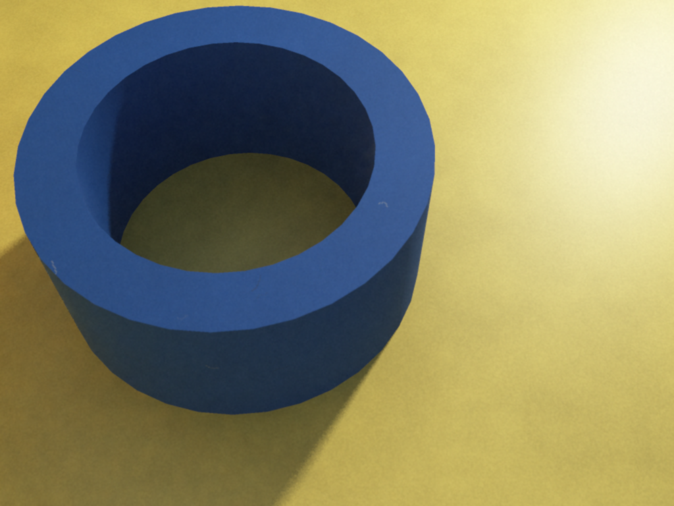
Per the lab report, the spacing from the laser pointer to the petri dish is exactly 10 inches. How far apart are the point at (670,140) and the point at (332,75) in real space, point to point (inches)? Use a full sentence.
From the point at (670,140) to the point at (332,75) it is 4.9 inches.
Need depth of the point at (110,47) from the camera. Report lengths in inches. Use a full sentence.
The depth of the point at (110,47) is 9 inches.
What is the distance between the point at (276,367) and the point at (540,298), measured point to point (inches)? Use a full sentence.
In the real scene, the point at (276,367) and the point at (540,298) are separated by 3.4 inches, point to point.
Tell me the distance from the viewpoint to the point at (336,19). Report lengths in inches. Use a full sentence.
The z-distance from the camera to the point at (336,19) is 12 inches.
